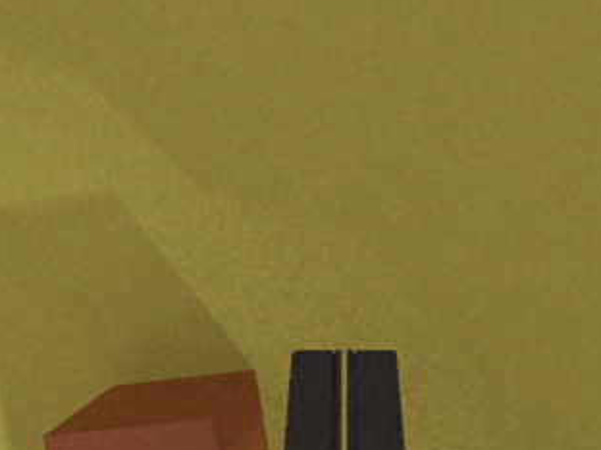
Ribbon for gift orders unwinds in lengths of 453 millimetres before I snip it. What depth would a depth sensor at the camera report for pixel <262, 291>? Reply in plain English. I'd say 172 millimetres.
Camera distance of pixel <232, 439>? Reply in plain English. The depth is 153 millimetres.
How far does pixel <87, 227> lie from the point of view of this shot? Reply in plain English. It's 178 millimetres away.
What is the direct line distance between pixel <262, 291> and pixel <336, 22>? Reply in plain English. About 60 millimetres apart.
